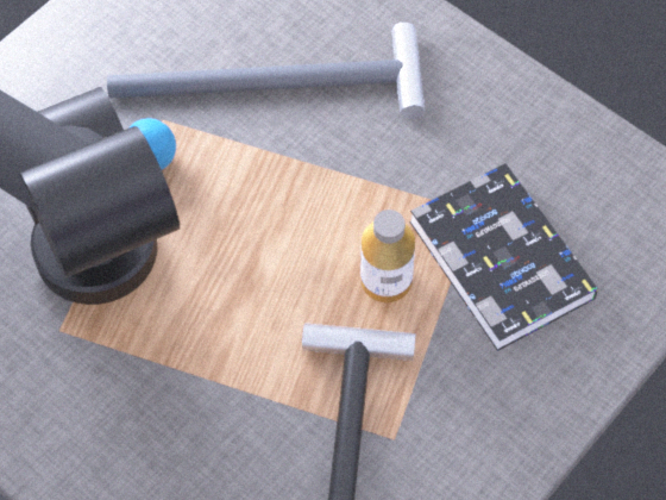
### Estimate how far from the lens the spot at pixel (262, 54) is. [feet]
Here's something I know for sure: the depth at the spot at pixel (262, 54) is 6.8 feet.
6.8

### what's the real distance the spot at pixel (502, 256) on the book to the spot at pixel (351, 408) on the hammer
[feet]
0.9

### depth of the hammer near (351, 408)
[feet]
5.8

